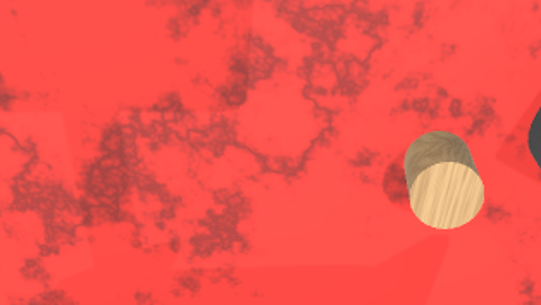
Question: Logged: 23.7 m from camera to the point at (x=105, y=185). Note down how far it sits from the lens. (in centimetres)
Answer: About 23.7 cm, going by the photo. Is 23.7 m a typo?

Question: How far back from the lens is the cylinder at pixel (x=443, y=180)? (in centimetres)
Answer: 19.7 cm

